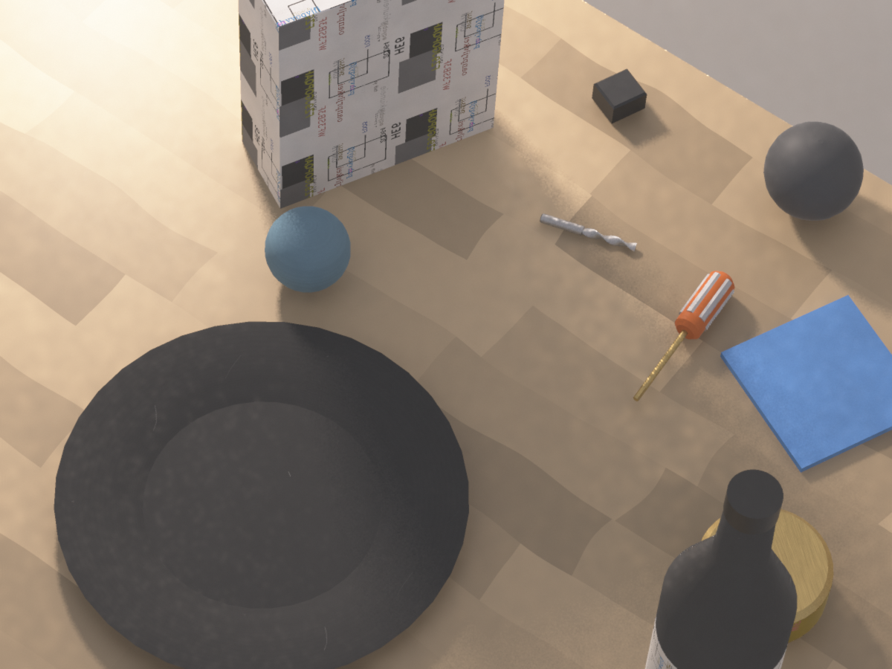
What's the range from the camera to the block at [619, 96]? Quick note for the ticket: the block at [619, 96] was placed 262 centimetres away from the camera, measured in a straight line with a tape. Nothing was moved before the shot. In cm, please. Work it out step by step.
Depth ≈ 262.0 cm (from the question)
So the depth is 262.0 cm.
